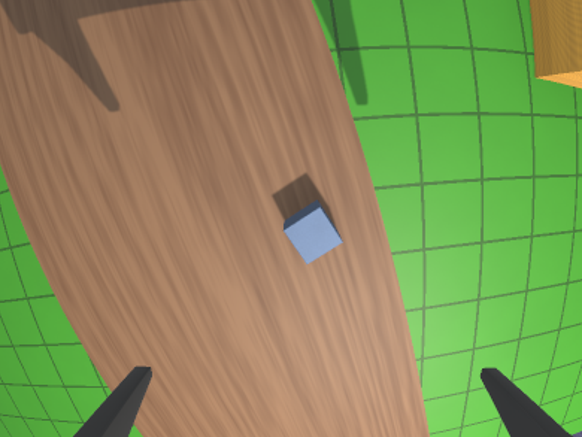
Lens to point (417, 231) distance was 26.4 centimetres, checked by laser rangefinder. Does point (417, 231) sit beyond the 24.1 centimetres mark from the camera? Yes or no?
yes
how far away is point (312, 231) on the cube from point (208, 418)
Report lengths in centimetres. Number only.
20.8
